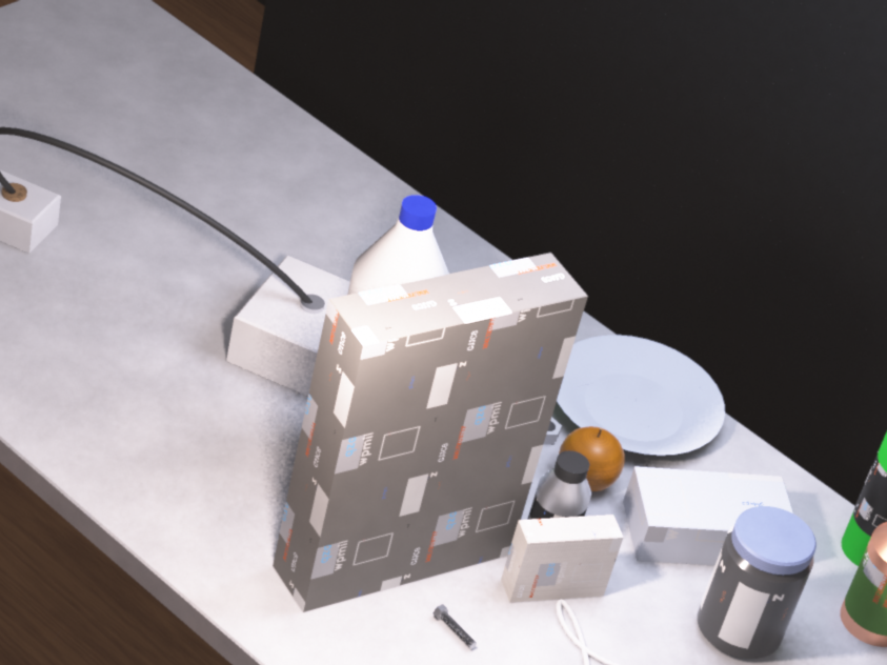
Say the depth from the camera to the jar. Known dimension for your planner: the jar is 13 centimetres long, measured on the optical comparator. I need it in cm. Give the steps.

True size ≈ 13.0 cm (from the question)
Opposite edges: (728, 654), (785, 510)
Apparent size = √((785 - 728)² + (654 - 510)²) = 155 px
Focal length ≈ 2430 px
Depth = focal length · true size / apparent size = 2430 · 13.0 / 155 = 203.8 cm
